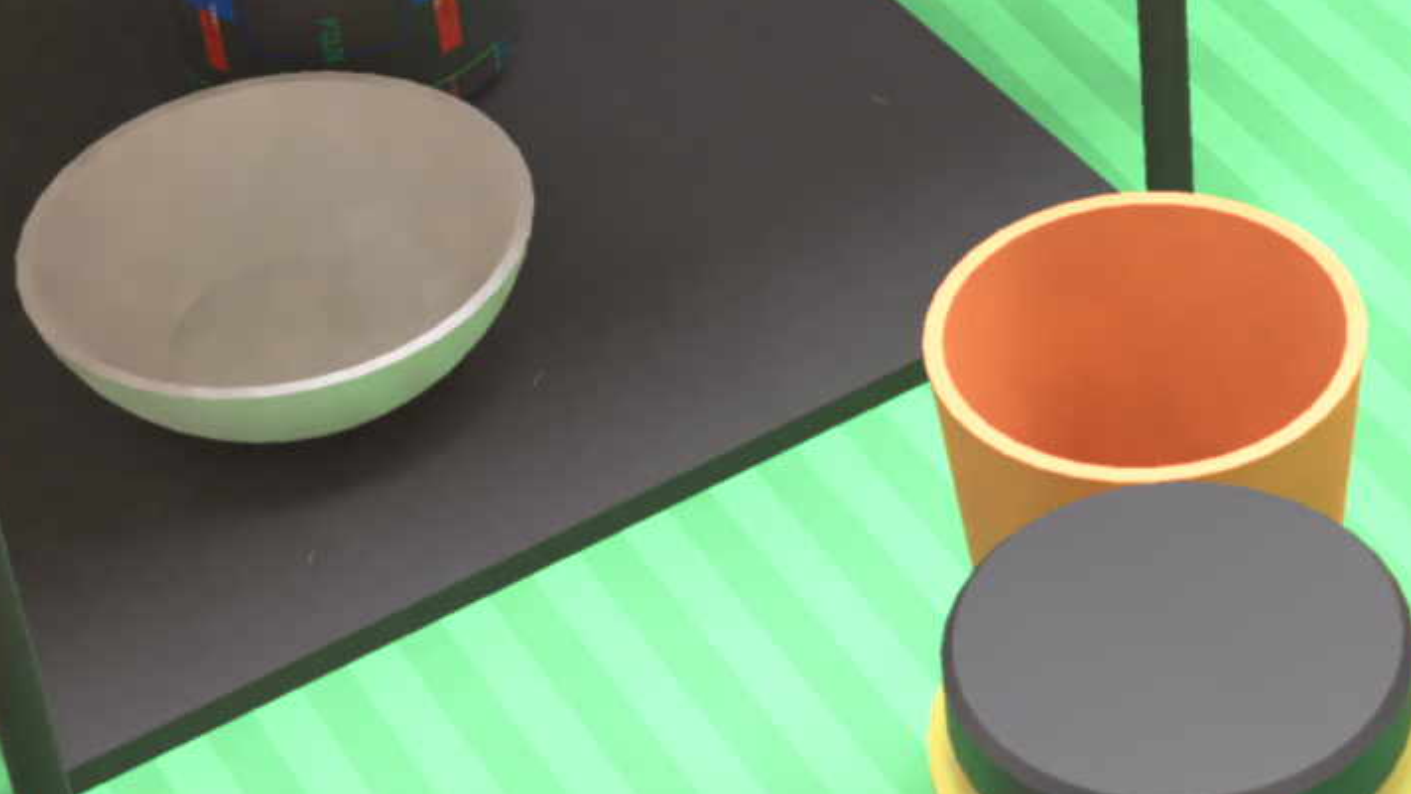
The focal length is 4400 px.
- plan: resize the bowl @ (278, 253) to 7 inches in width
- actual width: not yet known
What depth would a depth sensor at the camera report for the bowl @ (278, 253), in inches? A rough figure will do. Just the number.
36
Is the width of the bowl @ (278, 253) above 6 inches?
No.
